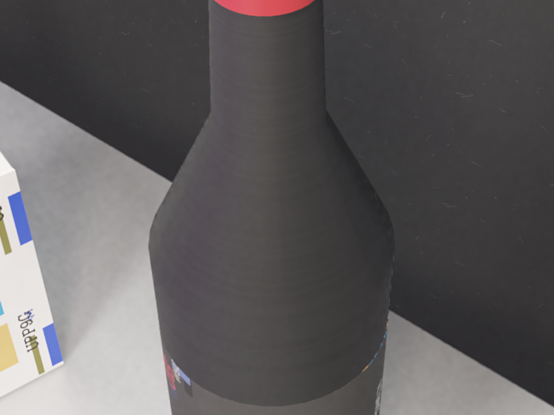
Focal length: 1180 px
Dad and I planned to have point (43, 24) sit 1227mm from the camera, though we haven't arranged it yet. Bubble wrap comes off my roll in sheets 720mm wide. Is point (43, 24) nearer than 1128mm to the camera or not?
Yes.

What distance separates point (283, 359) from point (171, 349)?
44mm.

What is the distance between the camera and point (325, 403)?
370mm.

